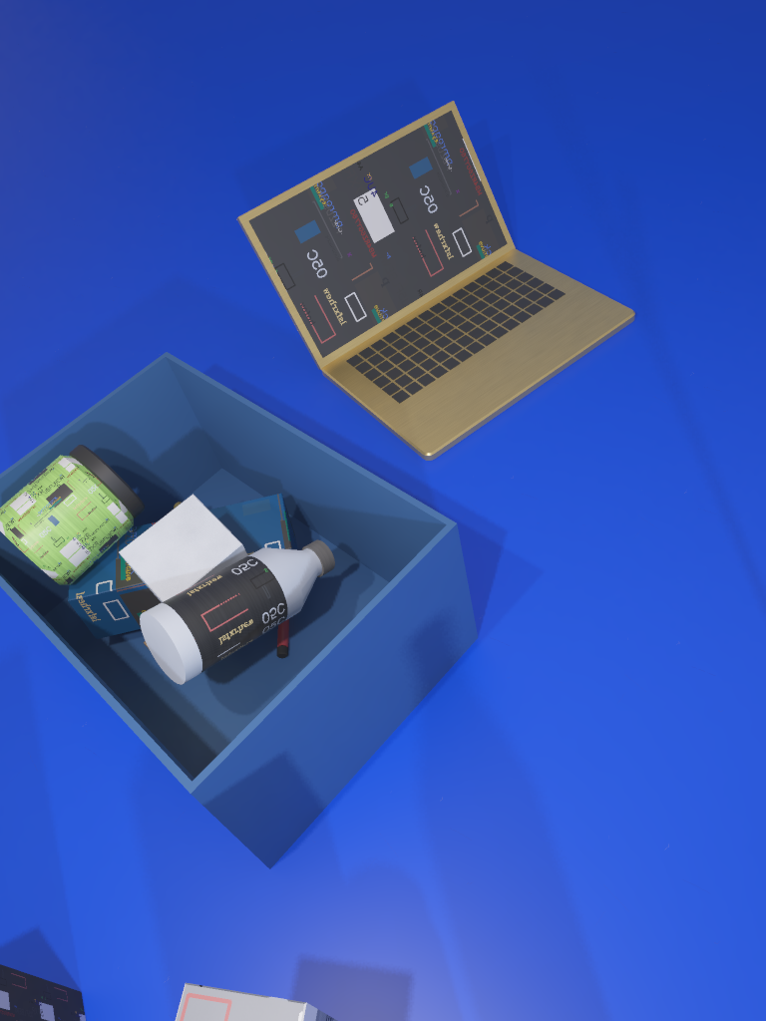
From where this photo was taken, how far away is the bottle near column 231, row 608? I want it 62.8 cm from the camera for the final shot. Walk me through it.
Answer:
Real size ≈ 6.0 cm
Endpoints: (221, 570), (260, 634)
Size in the image = sqrt((260 - 221)^2 + (634 - 570)^2) = 75 px
Focal length ≈ 790 px
Distance = focal length * real size / size in the image = 790 * 6.0 / 75 = 63.2 cm
